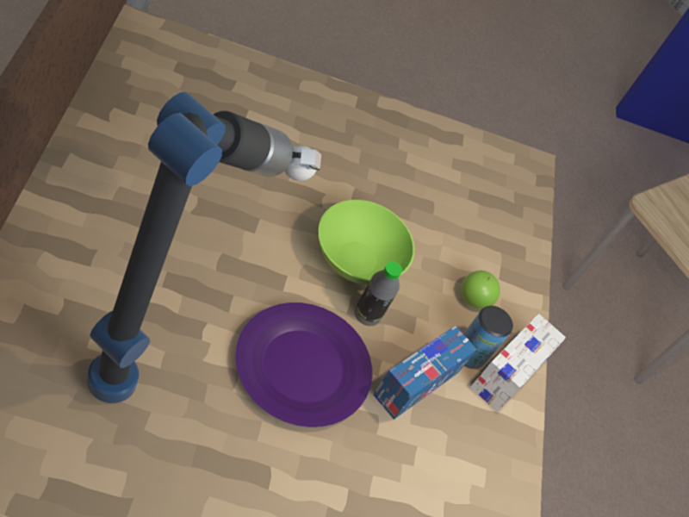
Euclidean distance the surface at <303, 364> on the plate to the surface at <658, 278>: 2 m
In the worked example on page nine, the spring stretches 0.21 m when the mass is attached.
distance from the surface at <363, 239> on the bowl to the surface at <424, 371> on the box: 0.35 m
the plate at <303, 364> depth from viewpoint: 1.6 m
